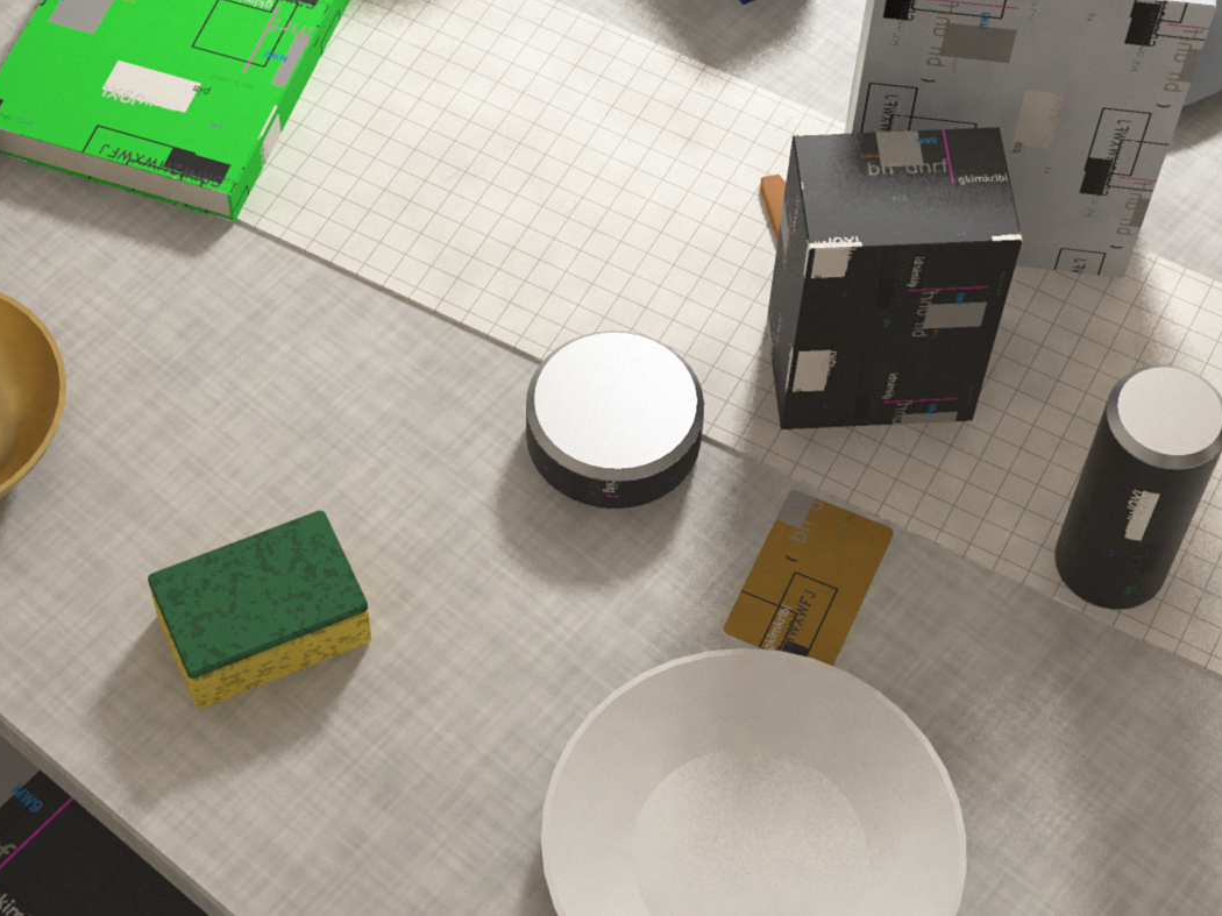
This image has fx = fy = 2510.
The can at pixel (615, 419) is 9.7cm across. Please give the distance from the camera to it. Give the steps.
Real span ≈ 9.7 cm (given)
Edge pixels: (526, 420), (703, 420)
Span in the image = 703 − 526 = 177 px
Distance from the camera = focal length × real span ÷ span in the image = 2510 × 9.7 ÷ 177 = 137.6 cm
